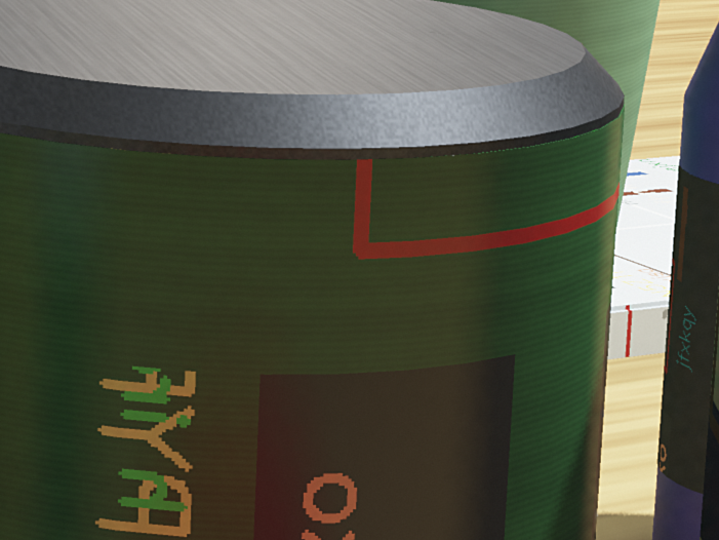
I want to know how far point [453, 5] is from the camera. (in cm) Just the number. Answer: 32.6
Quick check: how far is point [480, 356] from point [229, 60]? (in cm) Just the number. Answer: 3.6
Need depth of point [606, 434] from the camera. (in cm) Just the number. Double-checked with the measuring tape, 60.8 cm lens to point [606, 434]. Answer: 60.8
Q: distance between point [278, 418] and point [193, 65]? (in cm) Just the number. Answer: 3.7
